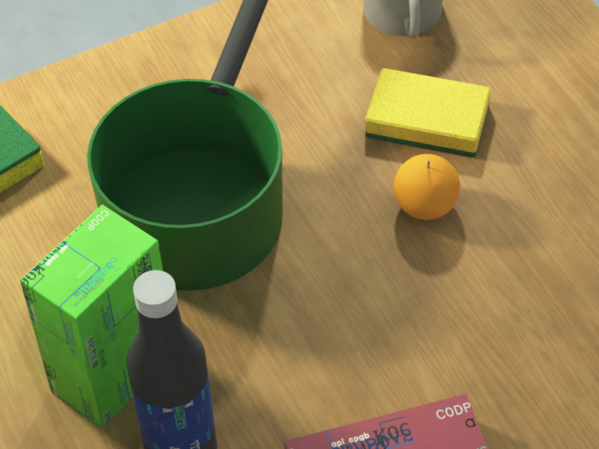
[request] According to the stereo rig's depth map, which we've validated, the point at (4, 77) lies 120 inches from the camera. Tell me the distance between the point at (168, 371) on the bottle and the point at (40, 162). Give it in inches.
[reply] It comes to 17.2 inches.
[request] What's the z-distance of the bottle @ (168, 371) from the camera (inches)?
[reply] It's 52.6 inches away.
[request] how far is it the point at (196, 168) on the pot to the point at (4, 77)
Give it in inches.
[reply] 56.9 inches
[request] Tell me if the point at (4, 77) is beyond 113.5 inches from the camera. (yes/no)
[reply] Yes.
